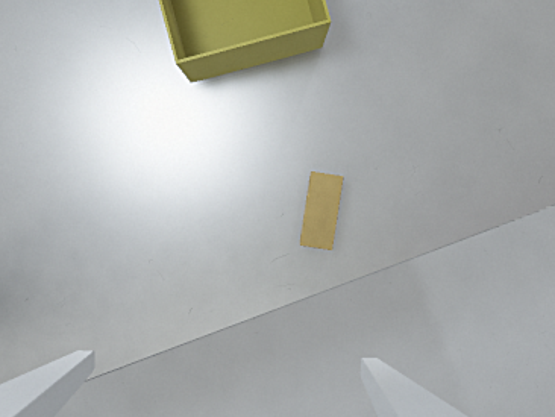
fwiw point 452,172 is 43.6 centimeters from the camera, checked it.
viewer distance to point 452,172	43.6 centimeters
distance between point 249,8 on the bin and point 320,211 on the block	21.7 centimeters
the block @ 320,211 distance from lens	42 centimeters
